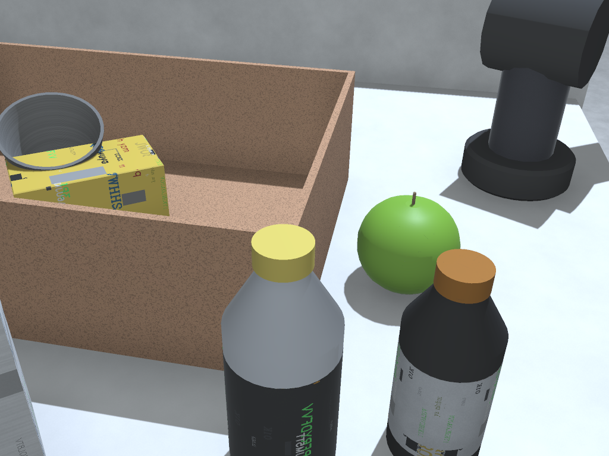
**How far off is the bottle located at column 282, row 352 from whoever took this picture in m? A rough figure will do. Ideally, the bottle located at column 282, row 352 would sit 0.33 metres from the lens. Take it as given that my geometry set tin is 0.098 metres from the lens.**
0.3 metres.

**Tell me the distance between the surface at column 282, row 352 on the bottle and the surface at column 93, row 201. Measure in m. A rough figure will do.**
0.31 metres.

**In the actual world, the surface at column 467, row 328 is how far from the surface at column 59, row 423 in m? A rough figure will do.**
0.26 metres.

